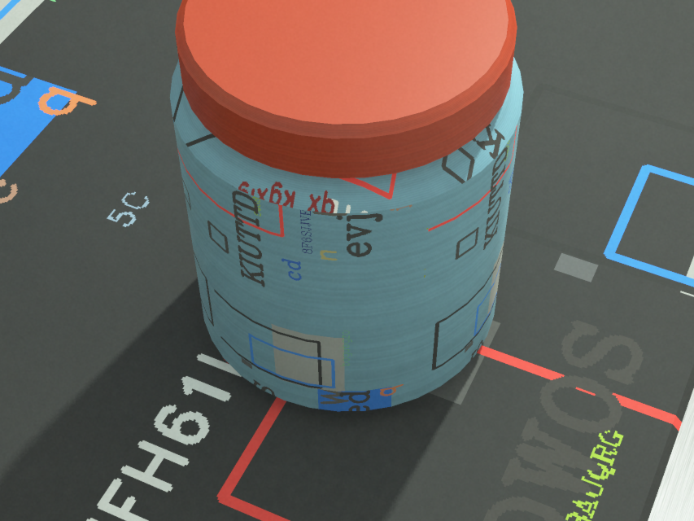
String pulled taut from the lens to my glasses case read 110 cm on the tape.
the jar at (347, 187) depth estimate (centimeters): 25.1
